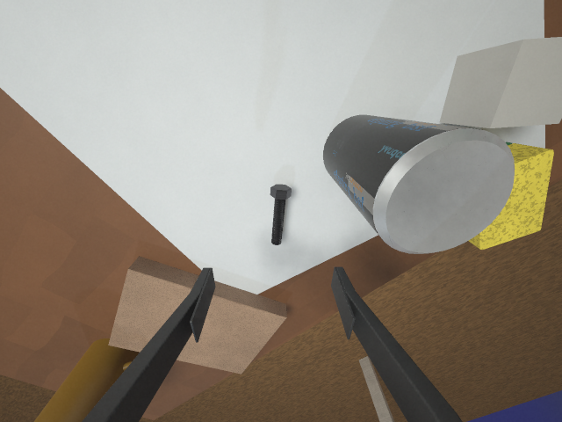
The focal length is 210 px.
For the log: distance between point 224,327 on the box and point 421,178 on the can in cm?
29.9 centimeters
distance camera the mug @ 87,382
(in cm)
27.6 centimeters
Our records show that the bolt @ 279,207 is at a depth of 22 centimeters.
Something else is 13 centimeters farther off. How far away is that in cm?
35 centimeters
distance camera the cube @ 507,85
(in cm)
14.2 centimeters
